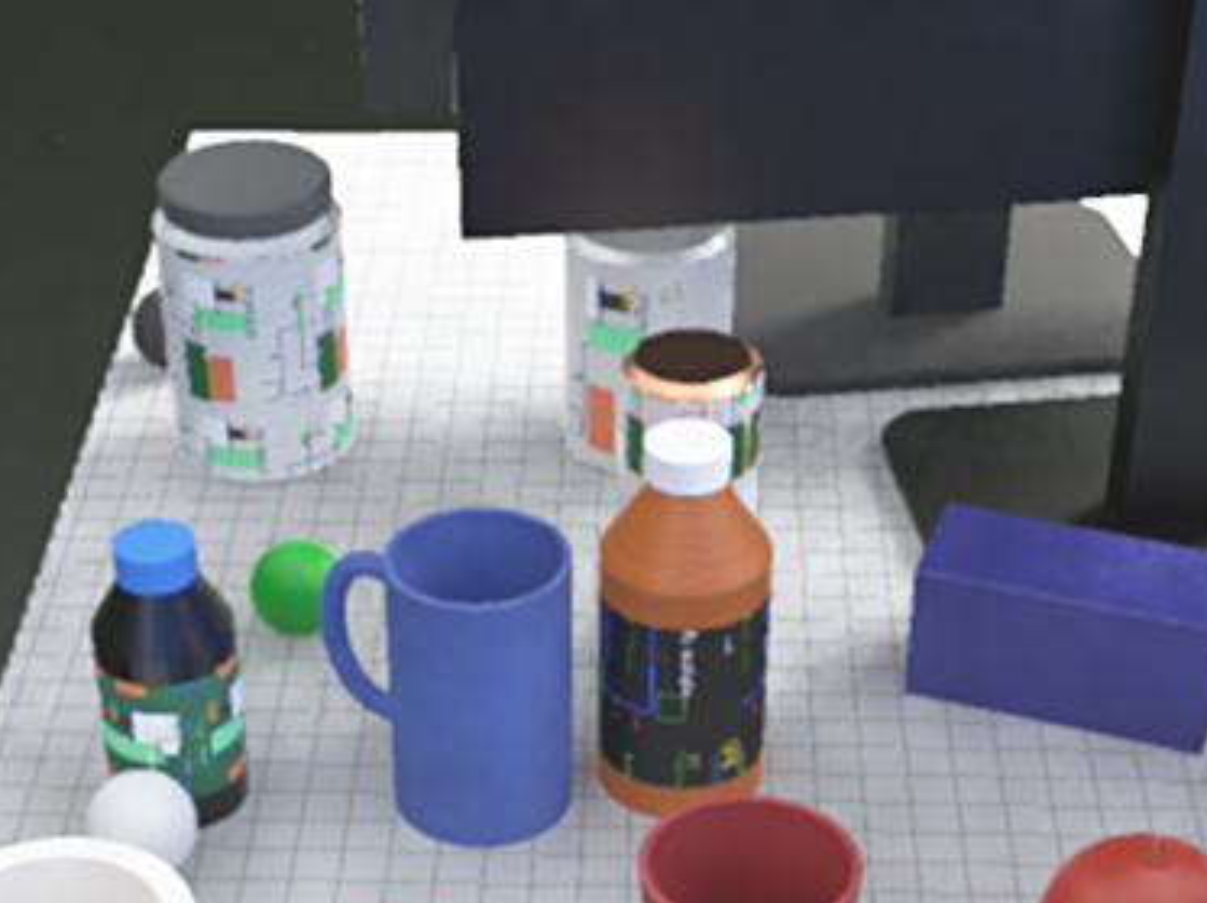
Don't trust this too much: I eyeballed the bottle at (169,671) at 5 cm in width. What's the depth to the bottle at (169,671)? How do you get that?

True span ~ 5.0 cm
Endpoints: (99, 681), (237, 667)
Span in pixels = sqrt((237 - 99)**2 + (681 - 667)**2) = 139 px
Focal length ~ 2730 px
Depth = focal length * true span / span in pixels = 2730 * 5.0 / 139 = 98.2 cm
